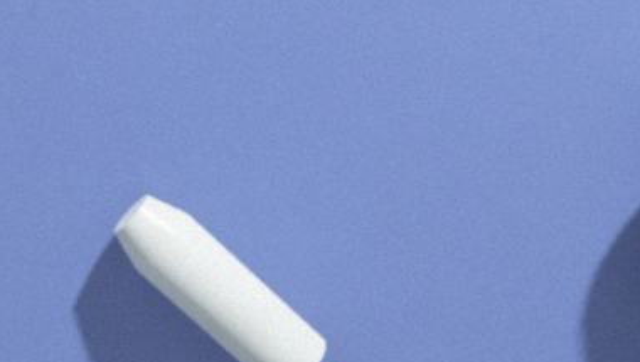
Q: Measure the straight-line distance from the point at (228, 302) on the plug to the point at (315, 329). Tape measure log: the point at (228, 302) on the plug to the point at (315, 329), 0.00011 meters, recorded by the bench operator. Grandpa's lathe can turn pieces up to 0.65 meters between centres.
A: It looks closer to 0.02 meters, so I'd double-check that 0.00011 meters.
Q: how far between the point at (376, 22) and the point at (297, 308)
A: about 0.05 meters
